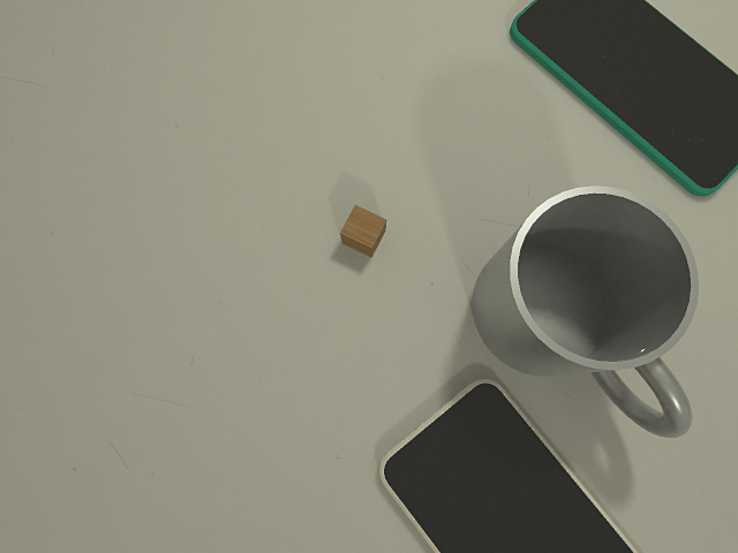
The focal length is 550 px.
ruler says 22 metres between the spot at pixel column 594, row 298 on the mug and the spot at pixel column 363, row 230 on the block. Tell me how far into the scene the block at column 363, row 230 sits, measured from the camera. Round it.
0.27 metres
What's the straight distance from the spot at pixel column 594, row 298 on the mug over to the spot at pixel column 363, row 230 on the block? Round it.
It looks closer to 0.12 metres, so I'd double-check that 22 metres.
